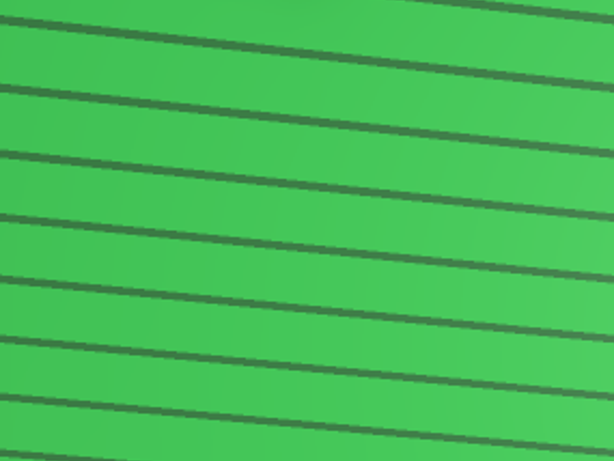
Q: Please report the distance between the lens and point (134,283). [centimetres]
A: 22.7
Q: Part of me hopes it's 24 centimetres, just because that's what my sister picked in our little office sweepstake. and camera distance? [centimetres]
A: 22.7
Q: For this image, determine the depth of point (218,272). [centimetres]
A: 22.8
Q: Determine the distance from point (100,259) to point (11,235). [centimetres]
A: 2
